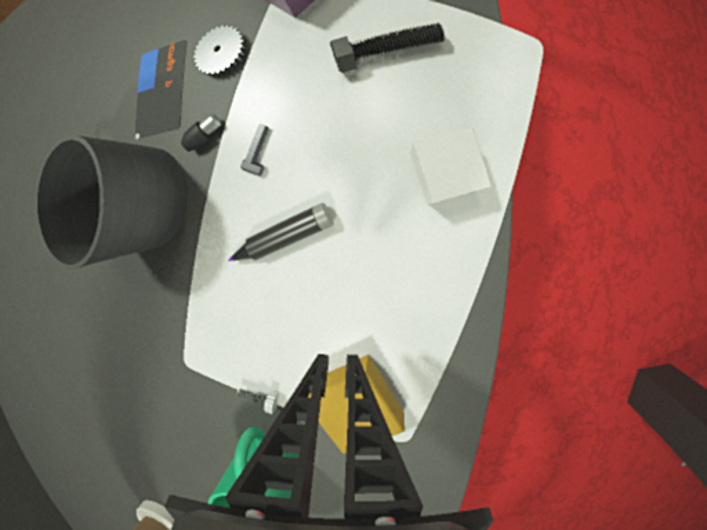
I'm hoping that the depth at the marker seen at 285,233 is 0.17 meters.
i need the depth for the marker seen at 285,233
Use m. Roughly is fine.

Around 0.22 meters

